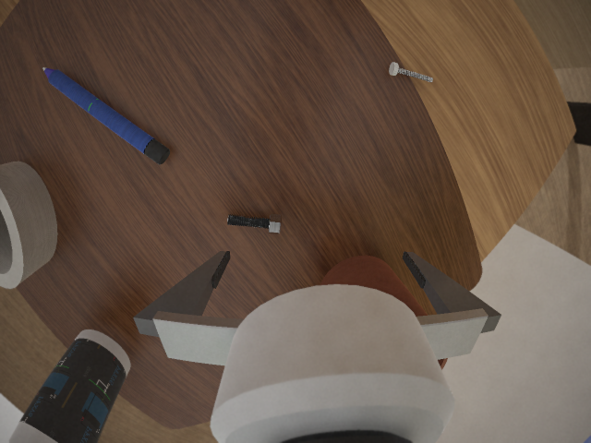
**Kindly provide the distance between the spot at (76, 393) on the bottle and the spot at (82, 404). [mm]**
11

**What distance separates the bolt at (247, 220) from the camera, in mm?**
182

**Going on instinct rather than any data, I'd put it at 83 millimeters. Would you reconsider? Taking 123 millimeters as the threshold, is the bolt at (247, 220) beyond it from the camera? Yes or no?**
yes

